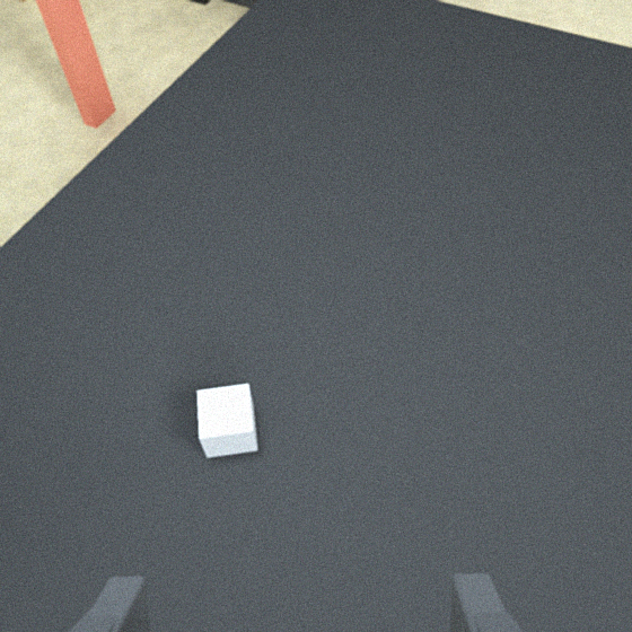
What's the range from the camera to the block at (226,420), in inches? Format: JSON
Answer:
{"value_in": 15.7}
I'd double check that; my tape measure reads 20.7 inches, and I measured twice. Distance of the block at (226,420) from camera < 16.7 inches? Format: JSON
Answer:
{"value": false}
